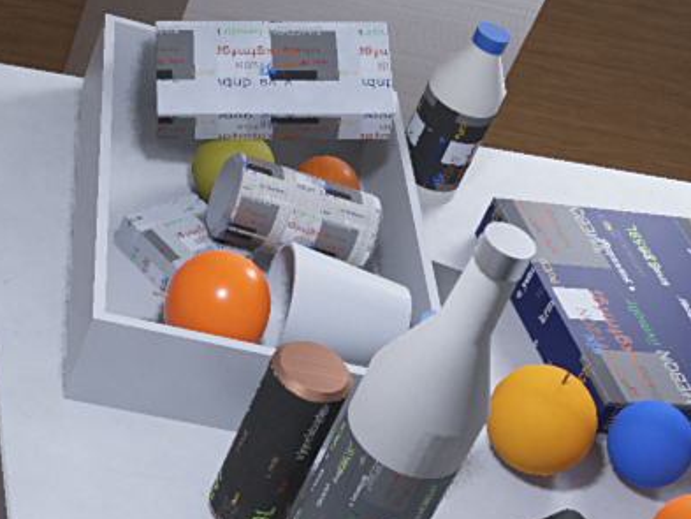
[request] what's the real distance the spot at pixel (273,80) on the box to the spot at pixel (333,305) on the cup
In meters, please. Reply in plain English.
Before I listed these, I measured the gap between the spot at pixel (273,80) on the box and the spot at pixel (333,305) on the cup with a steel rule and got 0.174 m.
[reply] I get 0.174 m.
